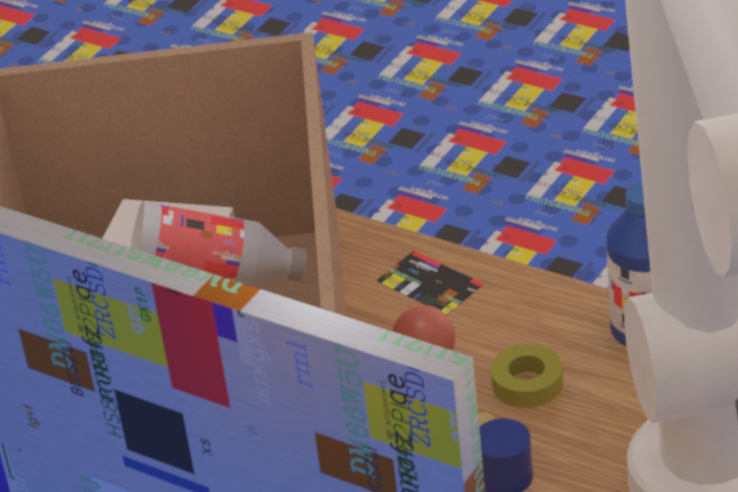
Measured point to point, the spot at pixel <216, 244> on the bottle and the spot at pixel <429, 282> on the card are 0.23 m apart.
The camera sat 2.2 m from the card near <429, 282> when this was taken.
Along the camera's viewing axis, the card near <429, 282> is 2.2 m out.
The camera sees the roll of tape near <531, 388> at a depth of 2.05 m.
